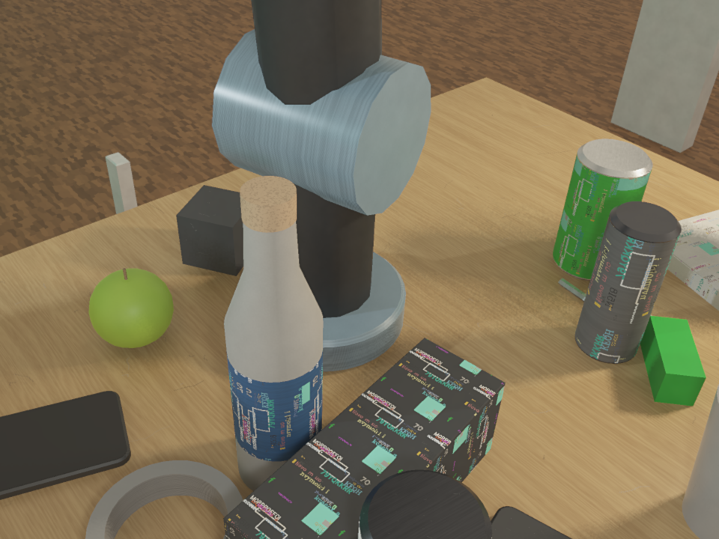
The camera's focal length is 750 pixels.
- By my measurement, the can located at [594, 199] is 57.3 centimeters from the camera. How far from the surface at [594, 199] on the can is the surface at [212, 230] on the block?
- around 29.4 centimeters
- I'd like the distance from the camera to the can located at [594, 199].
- 57.3 centimeters
